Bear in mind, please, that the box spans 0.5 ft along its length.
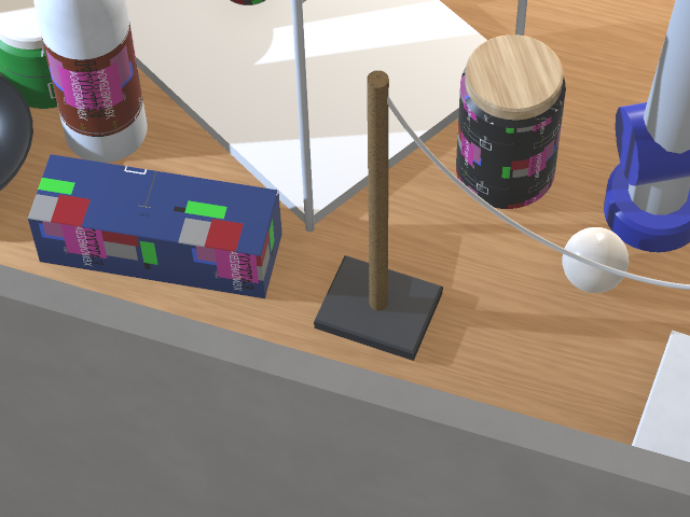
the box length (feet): 0.5
